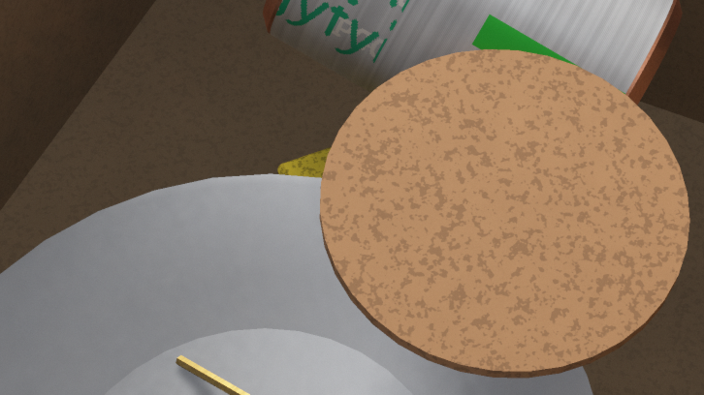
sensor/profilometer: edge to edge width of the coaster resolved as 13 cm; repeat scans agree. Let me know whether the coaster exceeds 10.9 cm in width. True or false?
True.
